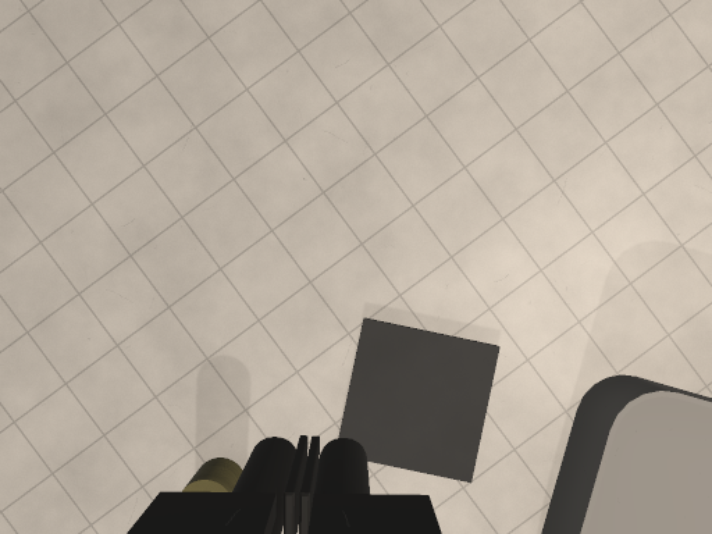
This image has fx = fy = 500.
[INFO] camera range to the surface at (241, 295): 0.338m
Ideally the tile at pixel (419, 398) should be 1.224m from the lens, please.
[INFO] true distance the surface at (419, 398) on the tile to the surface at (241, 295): 0.139m
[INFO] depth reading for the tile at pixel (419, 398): 0.333m
